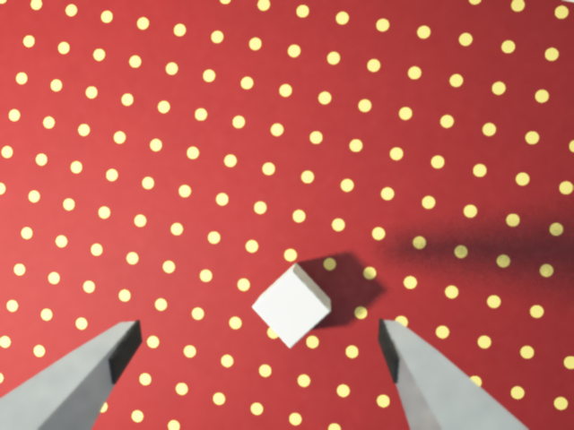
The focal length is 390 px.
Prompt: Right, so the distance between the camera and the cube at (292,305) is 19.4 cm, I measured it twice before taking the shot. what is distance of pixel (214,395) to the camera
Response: 22.6 cm

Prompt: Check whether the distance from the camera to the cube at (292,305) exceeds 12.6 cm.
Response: yes

